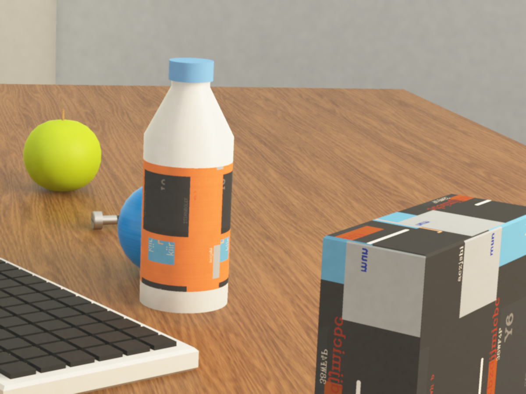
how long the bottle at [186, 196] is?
6.8 inches.
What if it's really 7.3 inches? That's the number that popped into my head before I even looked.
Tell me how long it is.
6.8 inches.
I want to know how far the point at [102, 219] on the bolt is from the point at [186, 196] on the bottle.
9.7 inches.
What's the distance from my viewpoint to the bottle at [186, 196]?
37 inches.
